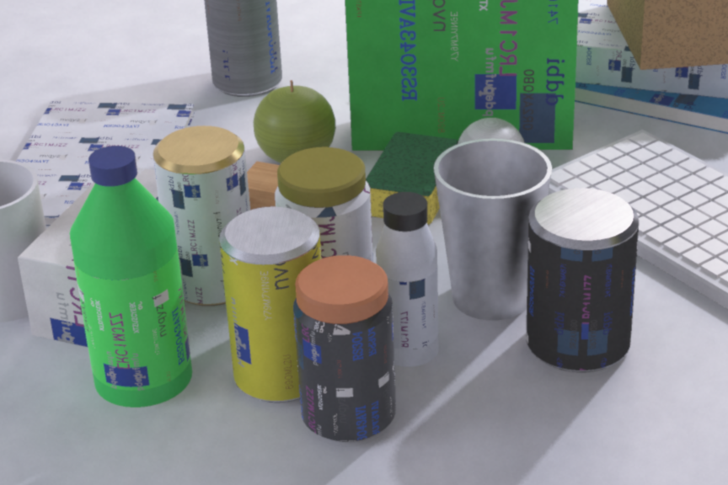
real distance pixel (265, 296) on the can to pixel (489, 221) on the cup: 172 millimetres.
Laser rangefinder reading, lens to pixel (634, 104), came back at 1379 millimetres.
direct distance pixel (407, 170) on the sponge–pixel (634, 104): 252 millimetres.
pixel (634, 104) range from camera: 1379 millimetres.
